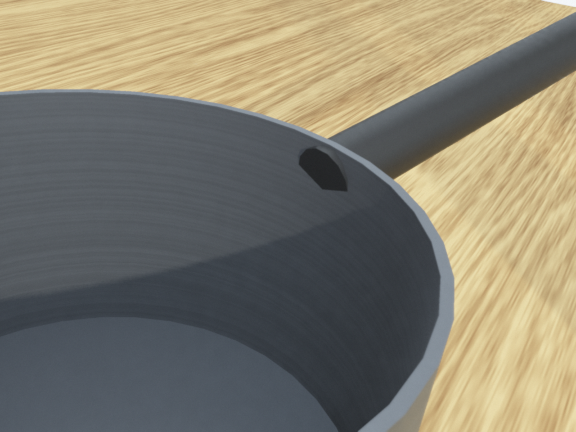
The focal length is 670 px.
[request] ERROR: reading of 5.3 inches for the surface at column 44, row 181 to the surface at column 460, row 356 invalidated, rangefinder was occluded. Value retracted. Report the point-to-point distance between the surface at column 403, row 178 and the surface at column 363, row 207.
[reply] That's roughly 8.7 inches.
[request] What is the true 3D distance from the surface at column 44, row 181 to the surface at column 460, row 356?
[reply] Around 6.8 inches, point to point.
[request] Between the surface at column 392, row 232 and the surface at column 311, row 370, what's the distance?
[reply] approx 3 inches
